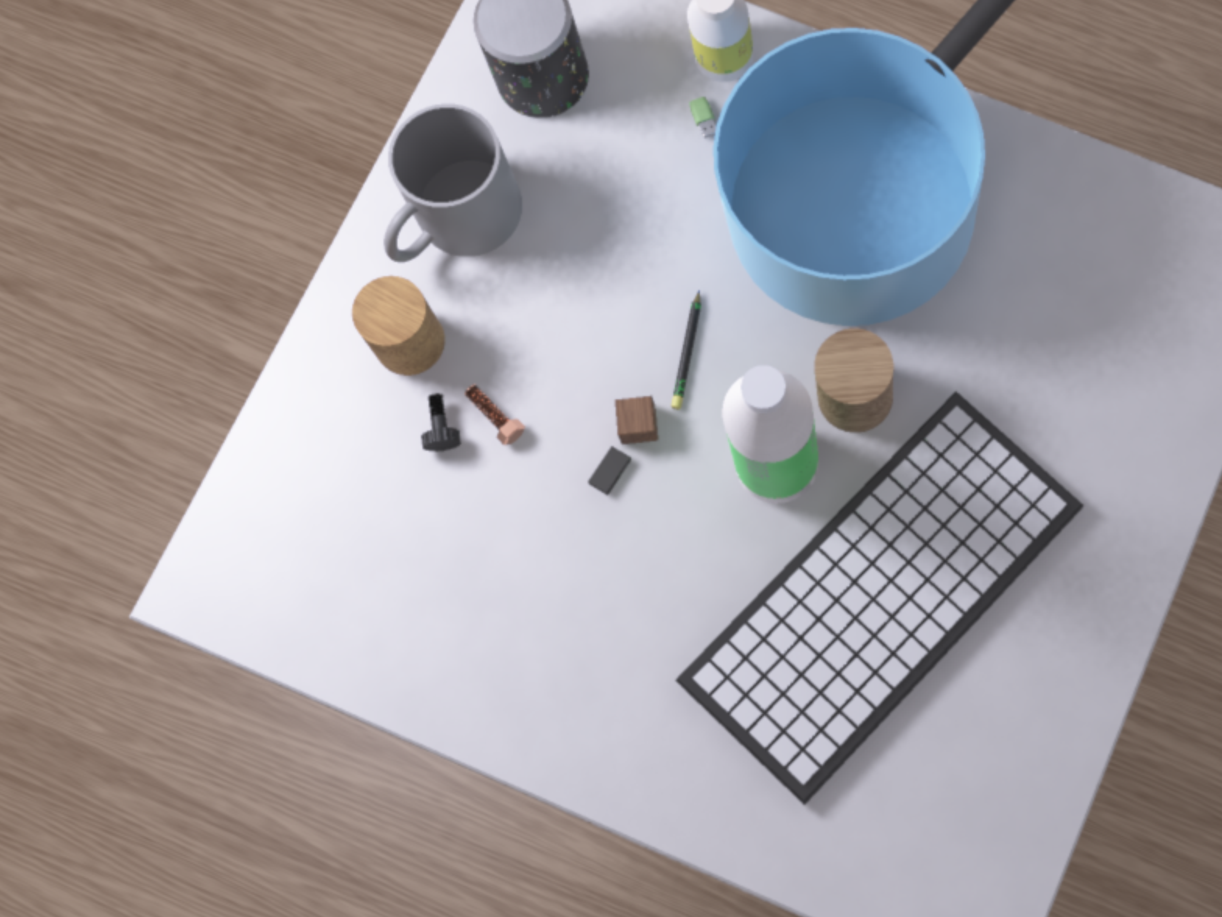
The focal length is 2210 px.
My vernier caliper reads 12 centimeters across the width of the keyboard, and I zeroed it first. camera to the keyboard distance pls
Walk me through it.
Actual size = 12.0 cm (your figure)
Endpoints: (817, 533), (943, 655)
Size in pixels = sqrt((943 - 817)**2 + (655 - 533)**2) = 175 px
Depth = focal length * actual size / size in pixels = 2210 * 12.0 / 175 = 151.5 cm
